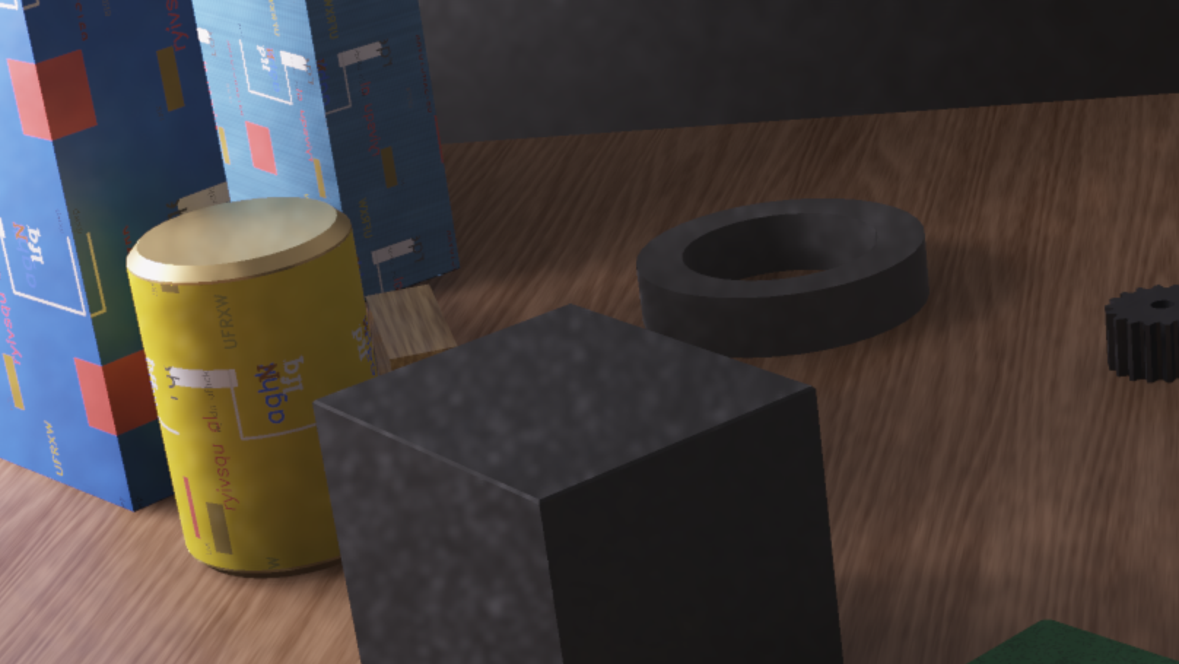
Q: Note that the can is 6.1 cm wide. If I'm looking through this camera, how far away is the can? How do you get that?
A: Physical size ≈ 6.1 cm (from the question)
Edges: (158, 409), (376, 366)
Size in pixels = √((376 - 158)² + (409 - 366)²) = 222 px
Focal length ≈ 2700 px
Depth = focal length · physical size / size in pixels = 2700 · 6.1 / 222 = 74.2 cm
